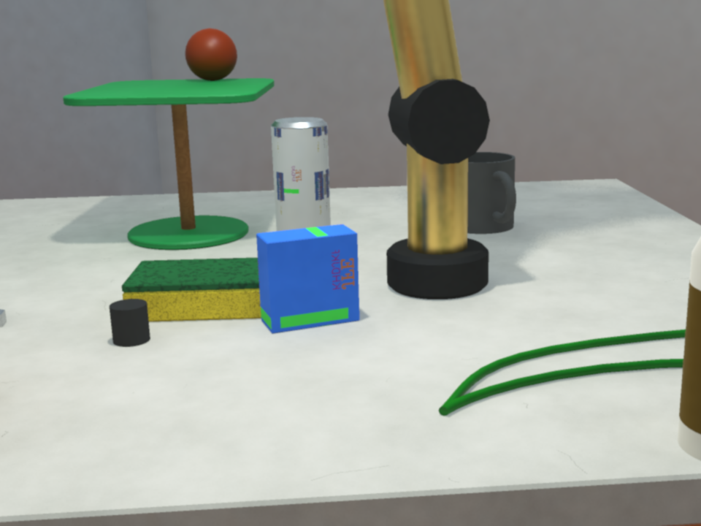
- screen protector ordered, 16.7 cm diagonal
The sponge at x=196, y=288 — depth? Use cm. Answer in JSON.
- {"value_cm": 71.5}
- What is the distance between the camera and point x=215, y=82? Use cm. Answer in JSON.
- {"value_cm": 99.5}
